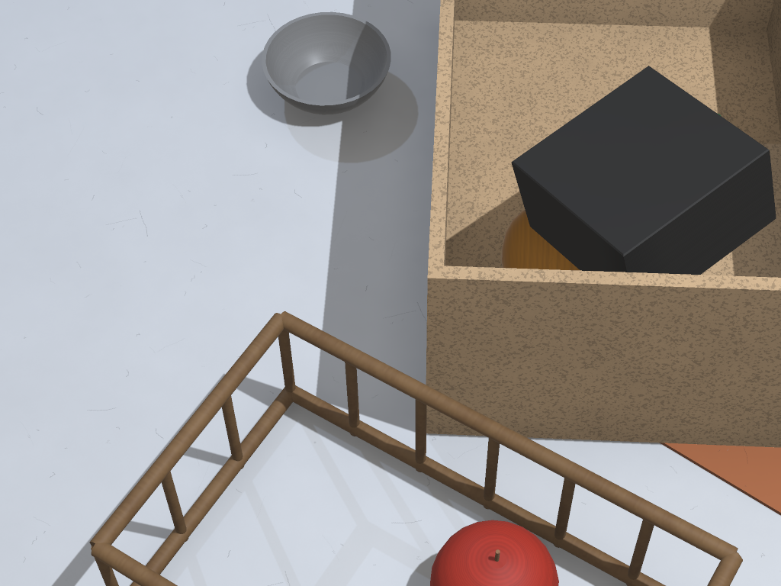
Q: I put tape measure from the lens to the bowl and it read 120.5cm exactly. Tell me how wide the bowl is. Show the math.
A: Depth ≈ 120.5 cm (your figure)
Opposite edges: (261, 63), (390, 63)
Apparent size = 390 - 261 = 129 px
Focal length ≈ 1470 px
Real size = depth · apparent size / focal length = 120.5 · 129 / 1470 = 10.6 cm
